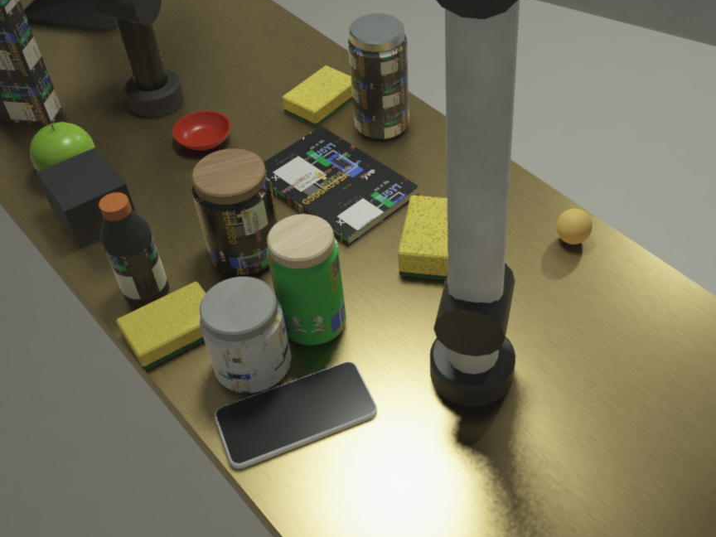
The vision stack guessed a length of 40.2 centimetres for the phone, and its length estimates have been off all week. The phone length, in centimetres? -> 15.6 centimeters.
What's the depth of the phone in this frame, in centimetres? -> 88.8 centimeters.
